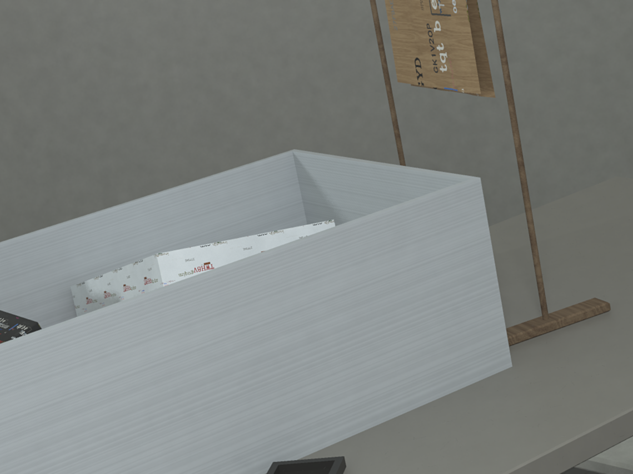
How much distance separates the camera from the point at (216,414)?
around 1.4m
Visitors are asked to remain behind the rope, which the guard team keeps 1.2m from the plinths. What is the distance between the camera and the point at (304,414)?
around 1.5m
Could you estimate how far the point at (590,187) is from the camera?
around 2.3m
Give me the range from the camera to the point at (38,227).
around 5m
